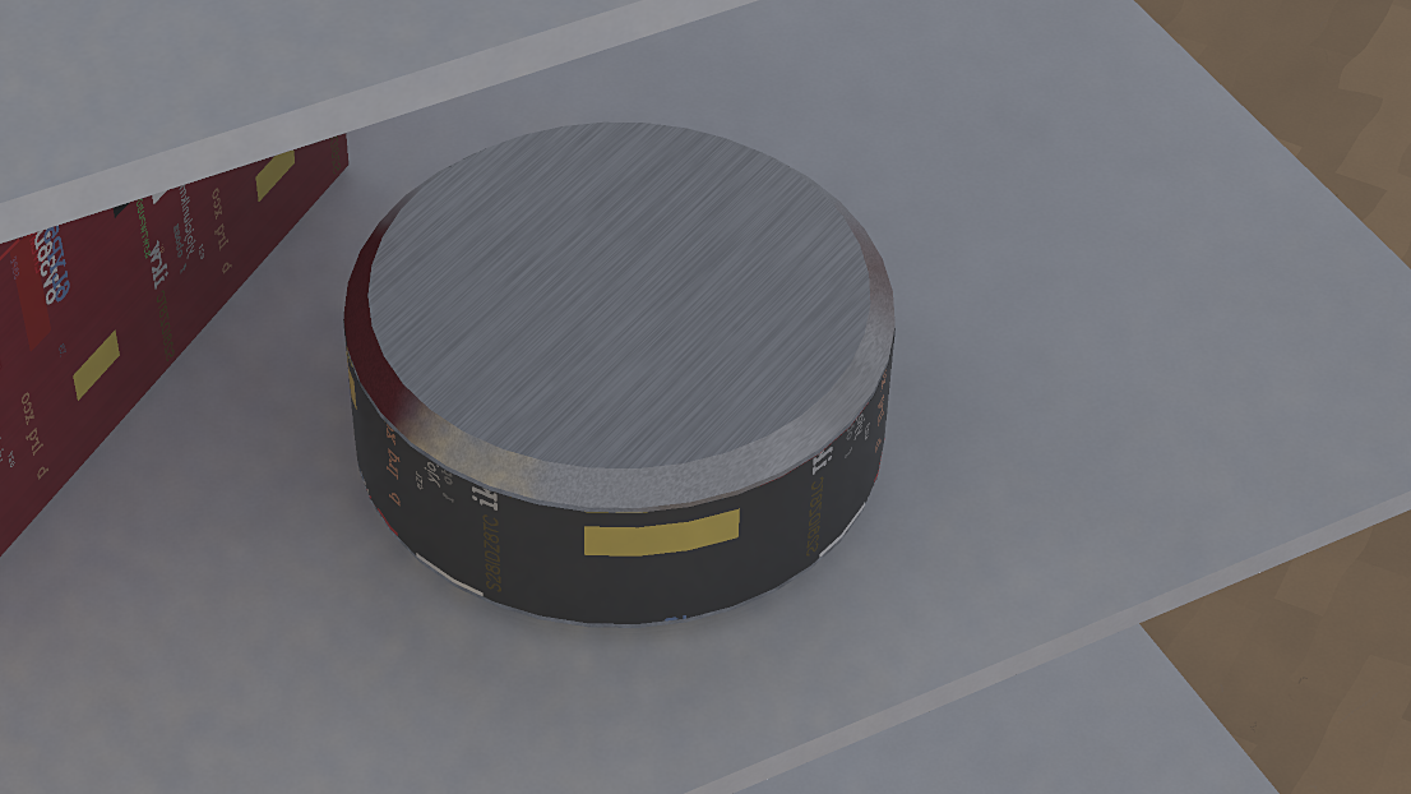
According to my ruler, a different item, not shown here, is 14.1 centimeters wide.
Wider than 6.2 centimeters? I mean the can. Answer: yes
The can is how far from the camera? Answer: 42 centimeters
